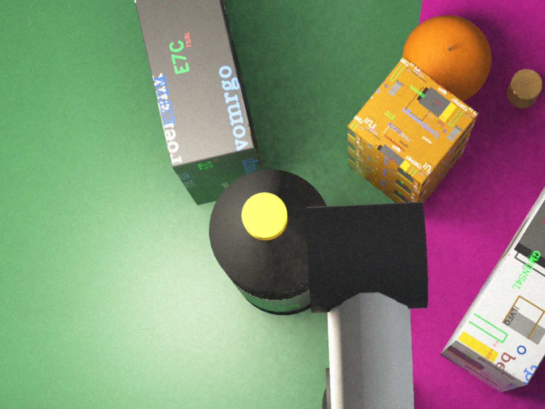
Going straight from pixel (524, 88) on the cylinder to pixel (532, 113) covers 4.3 cm.
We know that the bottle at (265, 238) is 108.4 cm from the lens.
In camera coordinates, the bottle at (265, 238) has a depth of 108.4 cm.
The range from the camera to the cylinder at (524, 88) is 135.6 cm.
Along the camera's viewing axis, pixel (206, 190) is 133.2 cm out.
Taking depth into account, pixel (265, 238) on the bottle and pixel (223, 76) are 17.2 cm apart.
